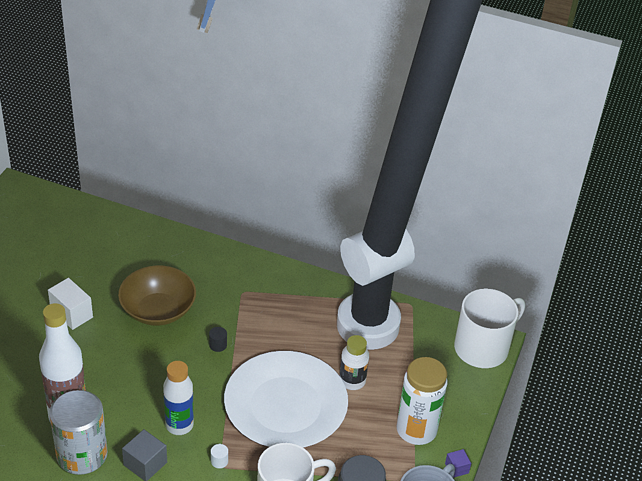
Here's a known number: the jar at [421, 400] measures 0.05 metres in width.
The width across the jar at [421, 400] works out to 0.05 metres.
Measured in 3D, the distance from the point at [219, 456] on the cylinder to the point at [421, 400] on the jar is 0.25 metres.
